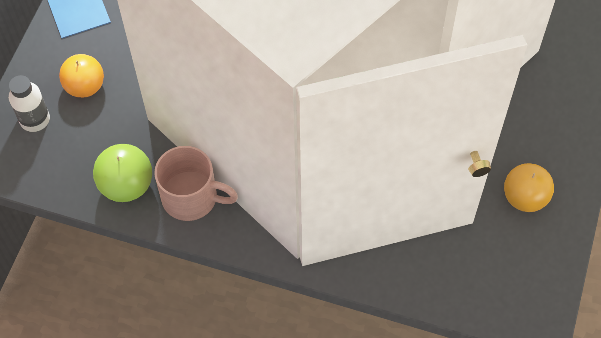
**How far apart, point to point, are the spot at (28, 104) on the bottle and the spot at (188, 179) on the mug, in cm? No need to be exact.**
25 cm

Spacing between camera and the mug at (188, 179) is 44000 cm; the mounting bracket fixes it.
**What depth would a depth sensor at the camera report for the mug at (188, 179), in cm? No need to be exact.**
44000 cm can't be right. It looks like about 160 cm.

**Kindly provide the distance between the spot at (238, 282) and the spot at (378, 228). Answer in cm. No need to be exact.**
75 cm

